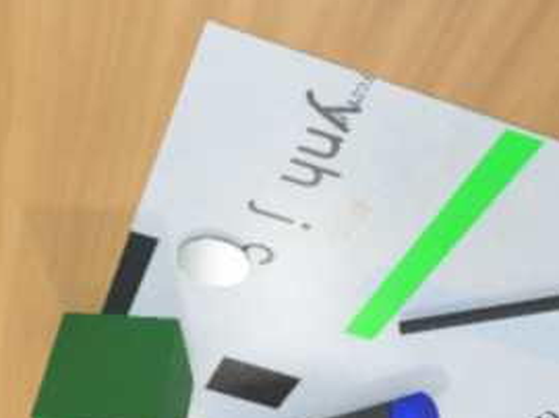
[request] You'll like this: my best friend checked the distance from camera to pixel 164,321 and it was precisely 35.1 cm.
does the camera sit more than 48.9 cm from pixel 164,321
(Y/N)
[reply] N.
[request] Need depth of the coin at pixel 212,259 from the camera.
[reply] 31.6 cm.
